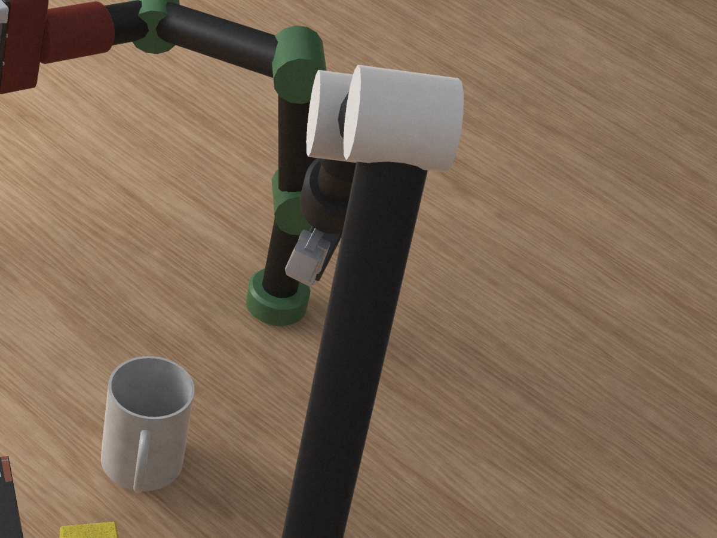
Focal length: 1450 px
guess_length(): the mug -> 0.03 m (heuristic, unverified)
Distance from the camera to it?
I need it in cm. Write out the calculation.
Physical size ≈ 14.2 cm
Opposite edges: (140, 492), (154, 356)
Apparent size = √((154 − 140)² + (492 − 356)²) = 137 px
Depth = focal length × physical size / apparent size = 1450 × 14.2 / 137 = 150.3 cm
